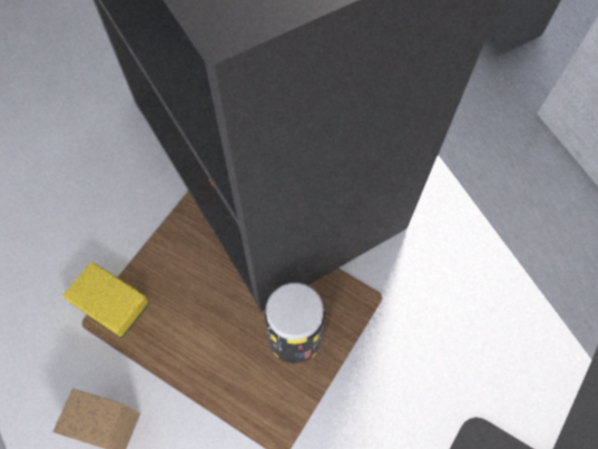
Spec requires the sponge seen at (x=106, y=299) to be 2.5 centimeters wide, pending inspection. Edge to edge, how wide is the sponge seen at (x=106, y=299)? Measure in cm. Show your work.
Depth ≈ 82.6 cm
Edges: (93, 317), (119, 279)
Apparent size = √((119 − 93)² + (317 − 279)²) = 46 px
Focal length ≈ 600 px
Real size = depth × apparent size / focal length = 82.6 × 46 / 600 = 6.3 cm
